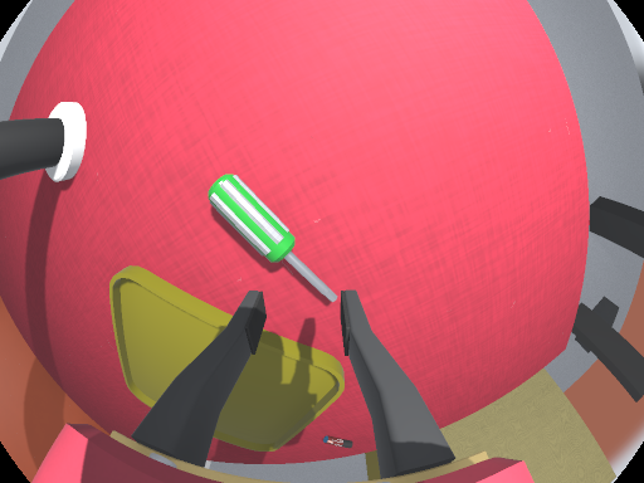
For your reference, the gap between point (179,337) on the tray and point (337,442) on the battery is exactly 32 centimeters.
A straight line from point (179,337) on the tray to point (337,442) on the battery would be 32 centimeters long.
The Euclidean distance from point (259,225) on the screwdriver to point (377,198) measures 9.5 centimeters.
